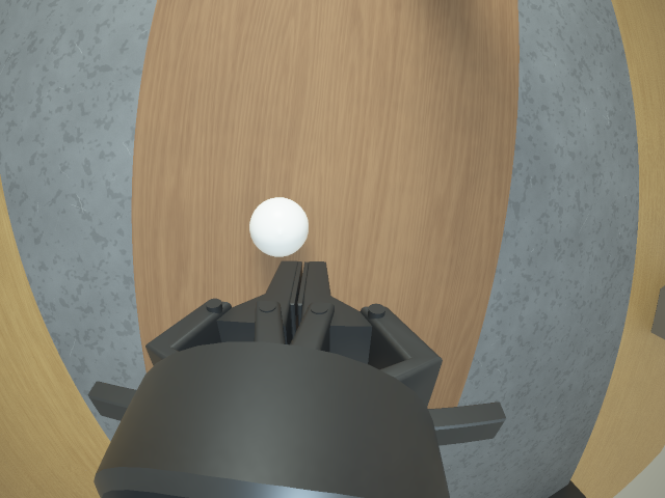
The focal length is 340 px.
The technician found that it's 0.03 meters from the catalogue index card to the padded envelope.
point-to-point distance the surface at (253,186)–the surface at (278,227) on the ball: 0.053 meters
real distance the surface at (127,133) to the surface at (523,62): 0.368 meters
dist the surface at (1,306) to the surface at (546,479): 1.634 meters
